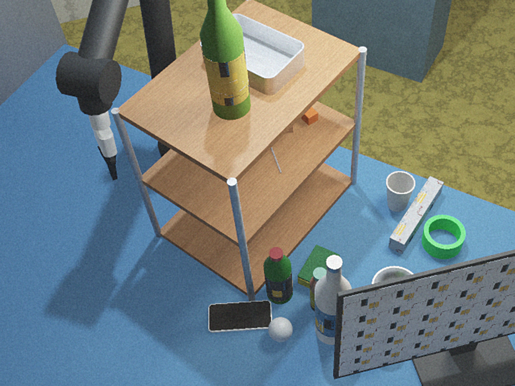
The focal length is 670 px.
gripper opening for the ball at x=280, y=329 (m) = 0.05
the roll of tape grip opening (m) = 0.09
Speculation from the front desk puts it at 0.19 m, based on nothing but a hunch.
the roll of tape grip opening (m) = 0.09
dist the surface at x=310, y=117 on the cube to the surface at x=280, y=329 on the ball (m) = 0.49
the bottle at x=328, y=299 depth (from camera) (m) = 1.35
